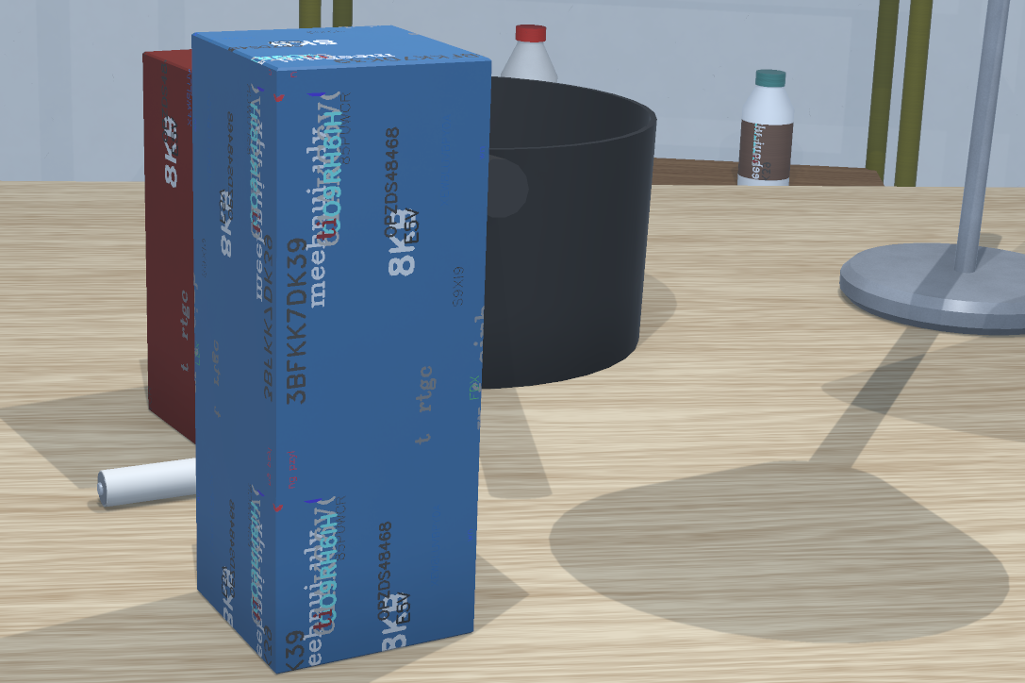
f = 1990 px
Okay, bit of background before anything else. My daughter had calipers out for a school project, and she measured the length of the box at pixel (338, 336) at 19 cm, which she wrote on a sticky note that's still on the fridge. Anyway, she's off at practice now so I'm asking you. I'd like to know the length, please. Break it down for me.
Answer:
Real size = 19.0 cm (your figure)
So the length is 19.0 cm.
